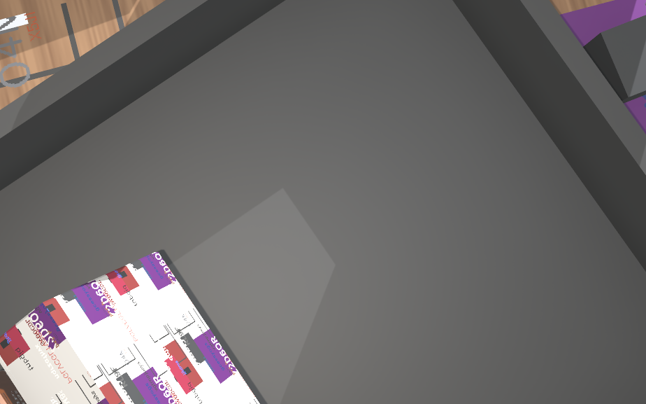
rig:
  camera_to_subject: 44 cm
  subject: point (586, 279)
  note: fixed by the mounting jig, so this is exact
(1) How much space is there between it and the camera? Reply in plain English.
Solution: That's given as 44 cm.
